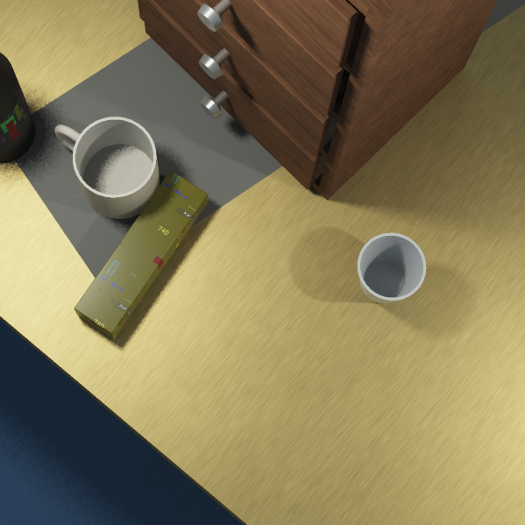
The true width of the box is 0.05m.
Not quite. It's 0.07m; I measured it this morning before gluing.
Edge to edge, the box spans 0.07m.
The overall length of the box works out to 0.24m.
